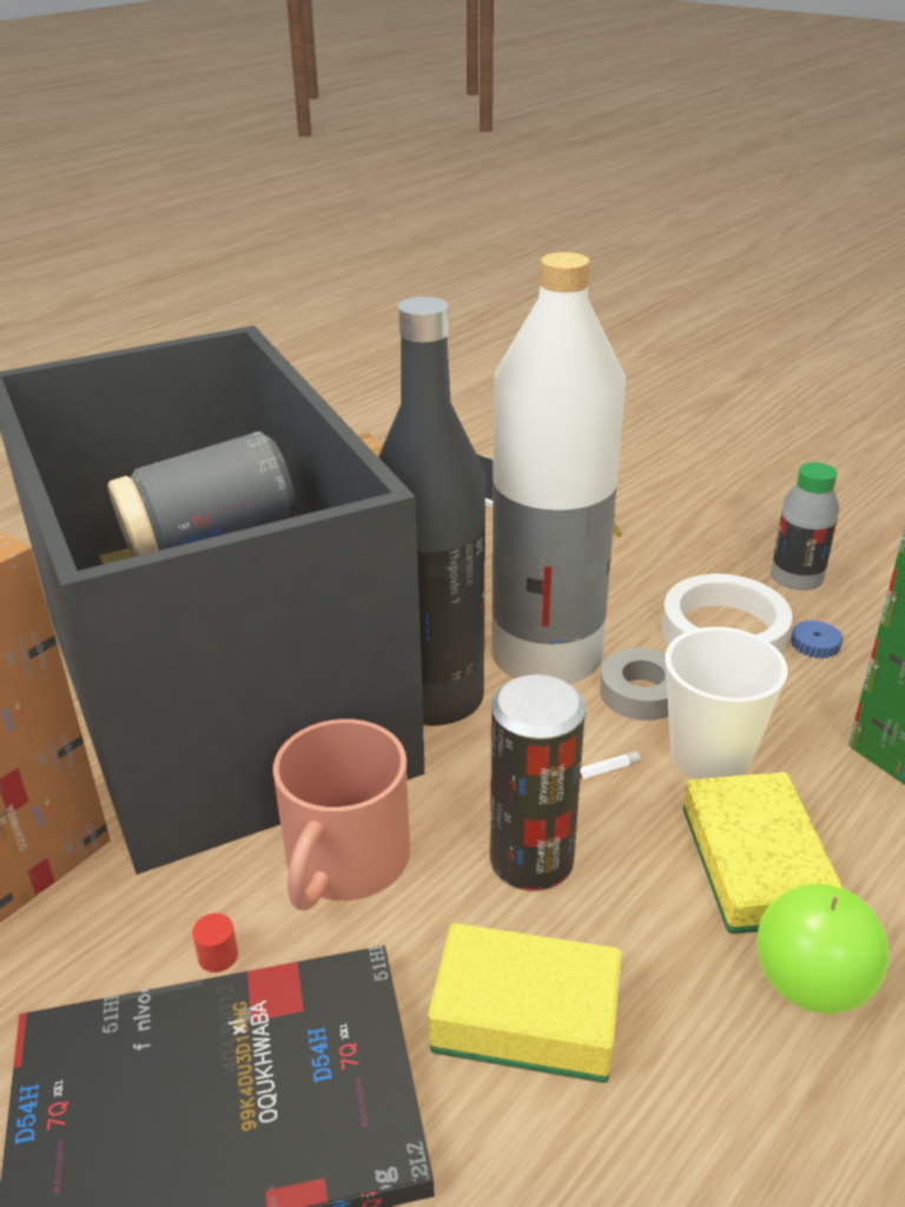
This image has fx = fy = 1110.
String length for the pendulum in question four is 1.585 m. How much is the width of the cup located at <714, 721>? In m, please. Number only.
0.07
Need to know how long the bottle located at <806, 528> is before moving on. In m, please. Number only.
0.108
